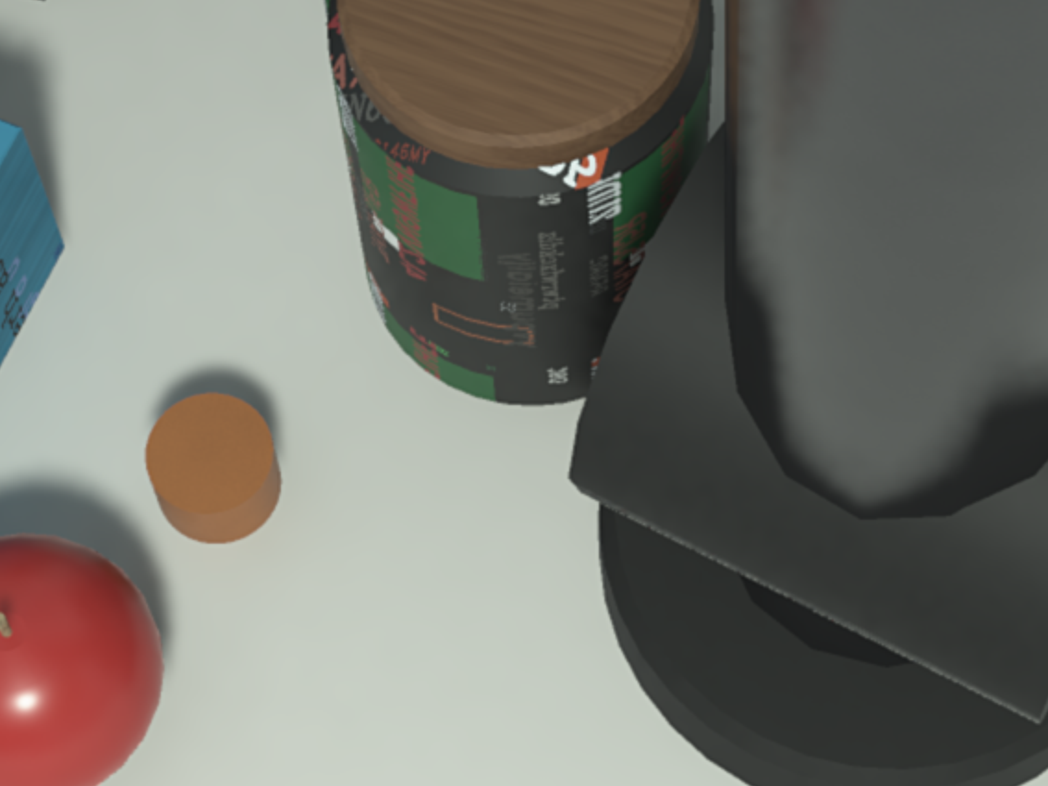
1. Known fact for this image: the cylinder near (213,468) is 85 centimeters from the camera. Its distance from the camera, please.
85 centimeters
